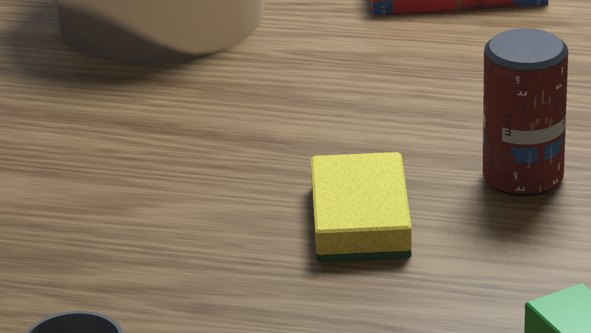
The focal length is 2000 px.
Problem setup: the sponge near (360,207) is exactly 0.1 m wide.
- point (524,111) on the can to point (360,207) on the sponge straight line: 0.2 m
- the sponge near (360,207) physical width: 0.1 m
